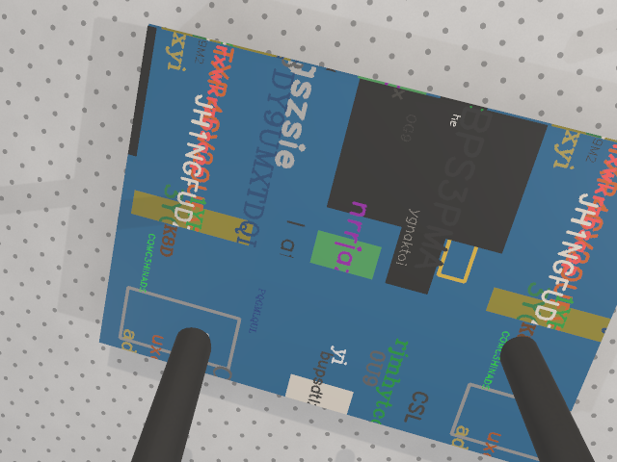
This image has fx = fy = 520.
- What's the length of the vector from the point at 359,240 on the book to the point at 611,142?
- 0.115 metres
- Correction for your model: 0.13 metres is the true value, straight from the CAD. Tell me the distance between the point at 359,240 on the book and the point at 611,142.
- 0.13 metres
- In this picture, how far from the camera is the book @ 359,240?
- 0.276 metres
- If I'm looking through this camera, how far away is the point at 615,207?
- 0.256 metres
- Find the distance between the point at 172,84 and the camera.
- 0.27 metres
